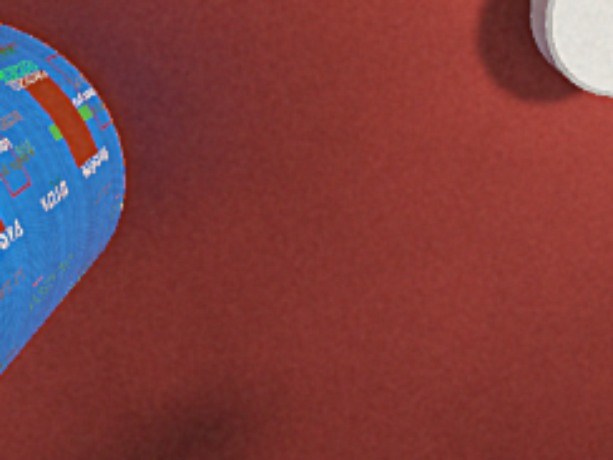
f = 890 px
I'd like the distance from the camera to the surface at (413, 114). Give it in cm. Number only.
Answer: 20.5
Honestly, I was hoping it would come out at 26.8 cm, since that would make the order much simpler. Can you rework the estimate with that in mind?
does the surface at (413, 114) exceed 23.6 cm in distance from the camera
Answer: No
